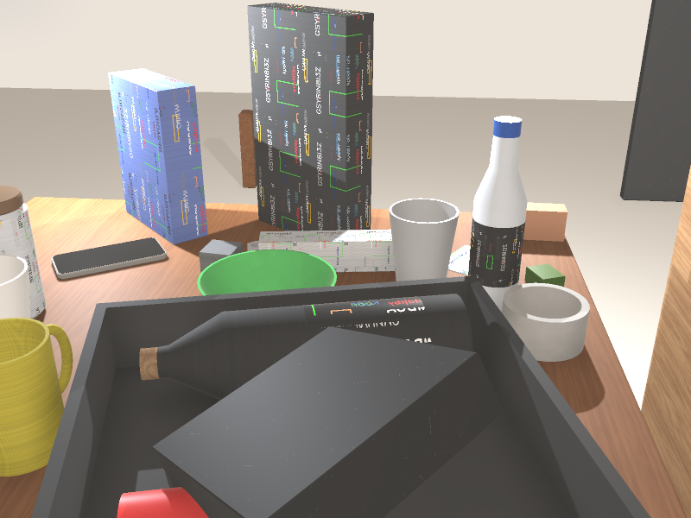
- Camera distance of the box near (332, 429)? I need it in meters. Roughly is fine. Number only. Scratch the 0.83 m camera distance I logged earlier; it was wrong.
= 0.44
